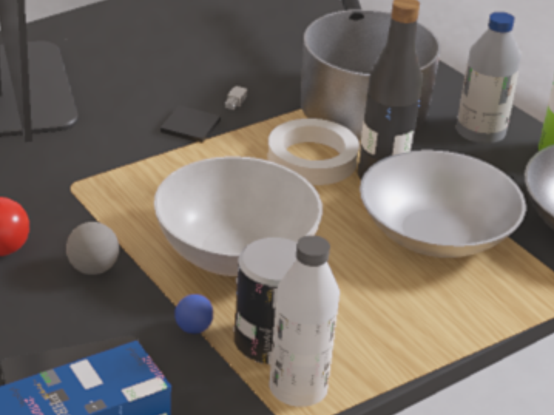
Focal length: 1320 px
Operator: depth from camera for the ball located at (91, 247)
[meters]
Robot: I'd say 1.38 m.
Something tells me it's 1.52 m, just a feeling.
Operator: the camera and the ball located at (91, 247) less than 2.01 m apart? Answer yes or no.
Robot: Yes
